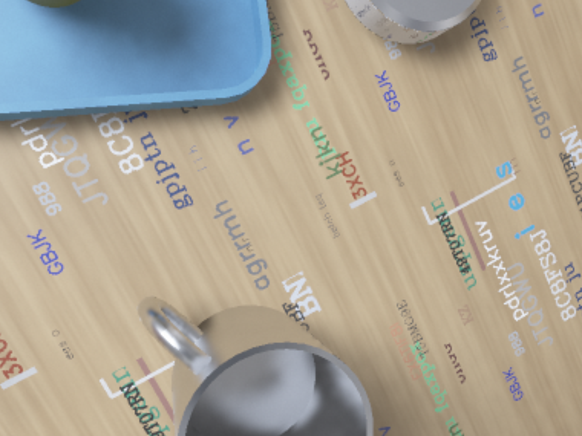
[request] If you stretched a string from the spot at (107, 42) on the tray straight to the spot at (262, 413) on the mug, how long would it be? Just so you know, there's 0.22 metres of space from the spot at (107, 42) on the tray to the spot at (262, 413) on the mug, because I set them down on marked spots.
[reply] 0.22 metres
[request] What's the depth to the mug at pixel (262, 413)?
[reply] 0.341 metres
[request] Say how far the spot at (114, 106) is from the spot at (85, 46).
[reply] 0.039 metres
